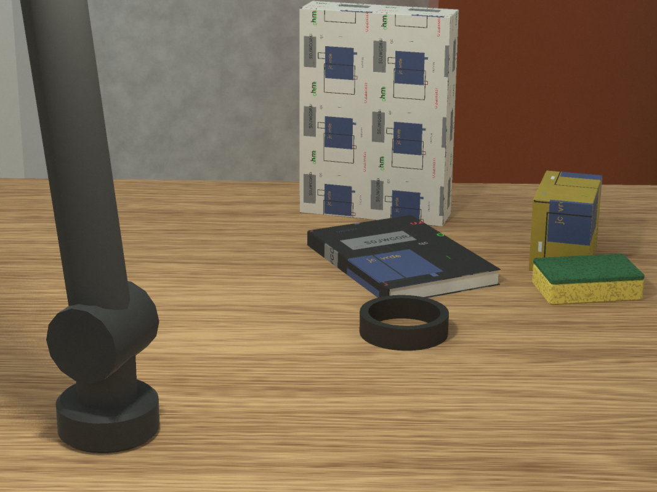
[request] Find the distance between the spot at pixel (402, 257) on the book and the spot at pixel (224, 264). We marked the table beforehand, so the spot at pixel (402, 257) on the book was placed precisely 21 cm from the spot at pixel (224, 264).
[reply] 21 cm
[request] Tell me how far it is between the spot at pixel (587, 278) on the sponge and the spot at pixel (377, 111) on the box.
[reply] 38 cm
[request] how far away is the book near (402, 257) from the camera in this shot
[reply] 160 cm
